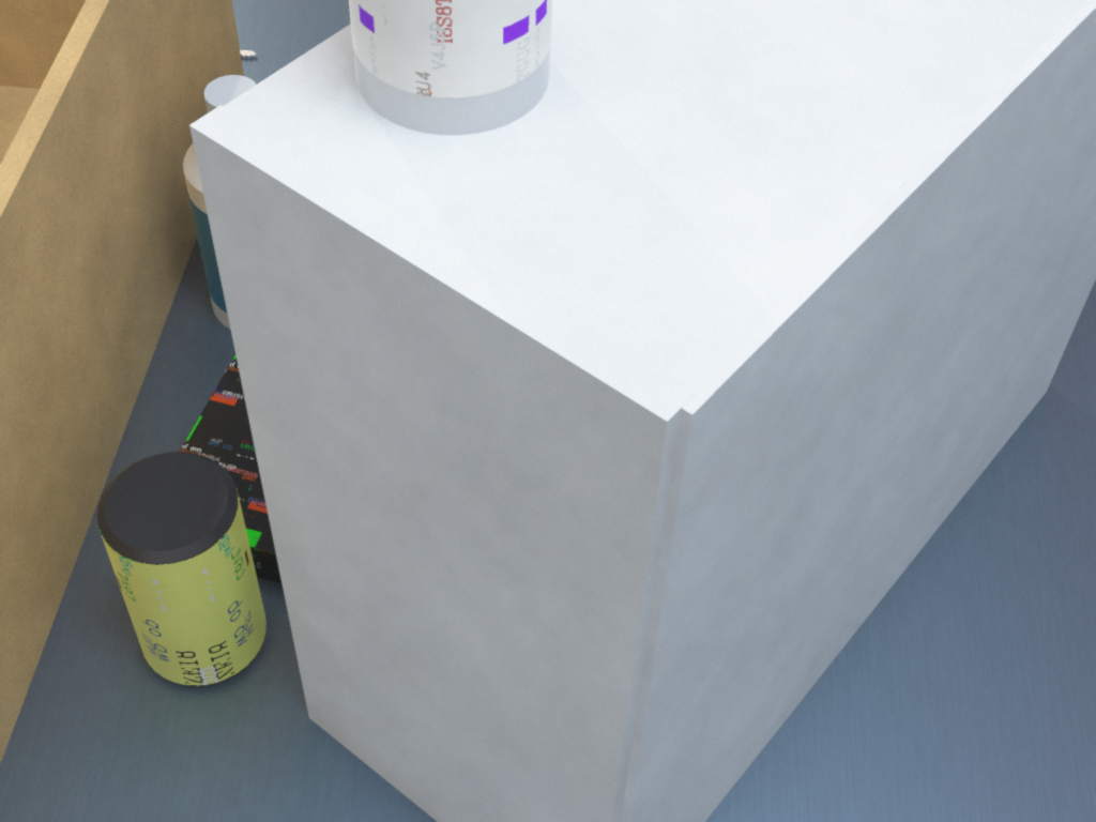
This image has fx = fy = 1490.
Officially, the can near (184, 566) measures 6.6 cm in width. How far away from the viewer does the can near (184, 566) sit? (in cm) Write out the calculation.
True size = 6.6 cm (from the question)
Edge pixels: (121, 589), (249, 547)
Apparent size = √((249 − 121)² + (589 − 547)²) = 135 px
Distance from the camera = focal length × true size ÷ apparent size = 1490 × 6.6 ÷ 135 = 72.8 cm
